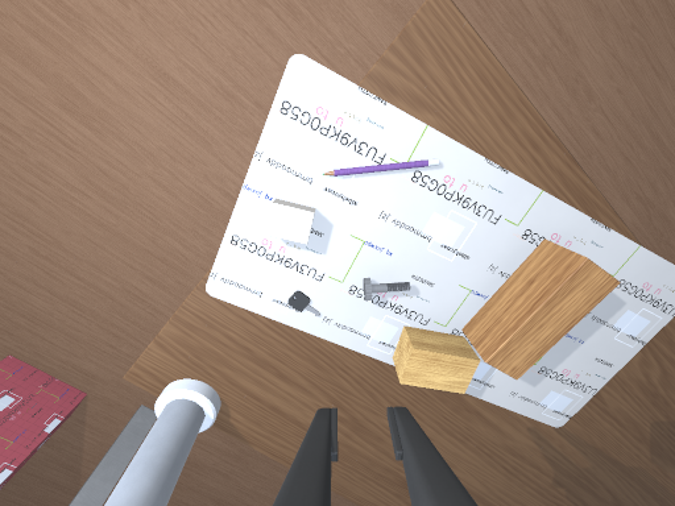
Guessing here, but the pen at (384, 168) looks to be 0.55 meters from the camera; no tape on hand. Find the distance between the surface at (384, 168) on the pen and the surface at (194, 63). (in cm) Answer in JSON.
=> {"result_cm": 92.3}
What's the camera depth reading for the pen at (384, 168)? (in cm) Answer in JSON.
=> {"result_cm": 32.8}
